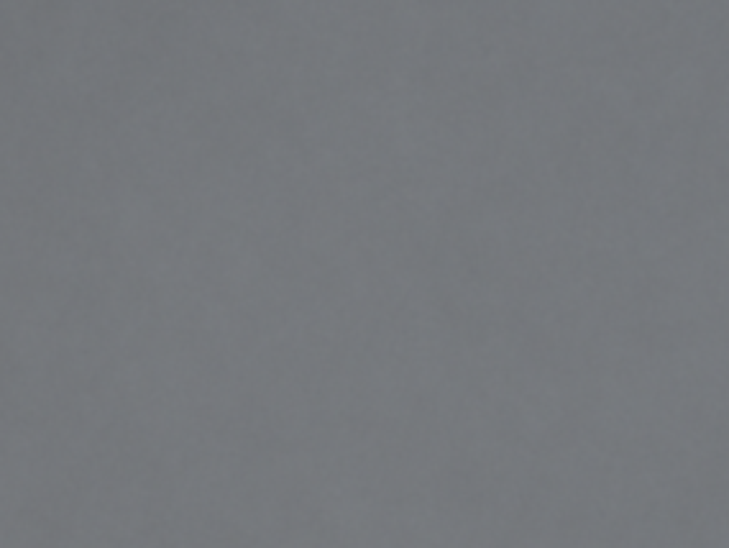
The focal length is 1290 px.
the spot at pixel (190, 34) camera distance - 9.1 in
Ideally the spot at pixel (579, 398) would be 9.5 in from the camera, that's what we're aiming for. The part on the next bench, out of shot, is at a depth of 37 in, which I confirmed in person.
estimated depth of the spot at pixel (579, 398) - 9.4 in
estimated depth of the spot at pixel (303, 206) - 9.2 in
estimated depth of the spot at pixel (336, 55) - 9.1 in
